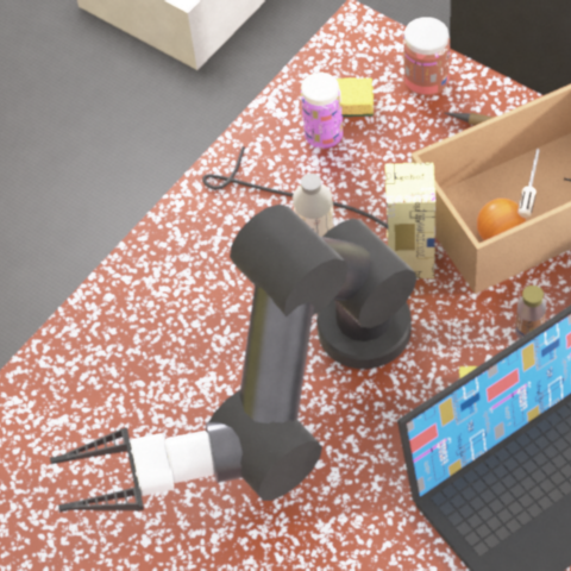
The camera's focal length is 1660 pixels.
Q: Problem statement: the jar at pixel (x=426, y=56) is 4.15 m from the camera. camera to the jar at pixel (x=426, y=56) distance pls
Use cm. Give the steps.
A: Depth = 415.0 cm (as stated)
So the depth is 415.0 cm.
